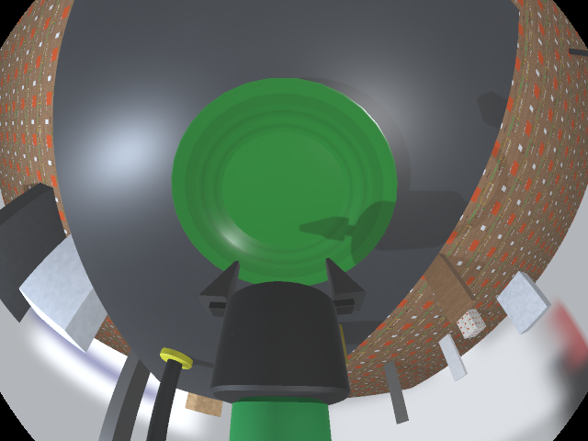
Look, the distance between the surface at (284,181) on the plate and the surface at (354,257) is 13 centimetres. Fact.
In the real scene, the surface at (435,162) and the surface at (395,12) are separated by 19 centimetres, point to point.
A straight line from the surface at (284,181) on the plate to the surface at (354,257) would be 13 centimetres long.
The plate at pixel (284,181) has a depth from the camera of 23 centimetres.
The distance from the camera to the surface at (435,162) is 22 centimetres.
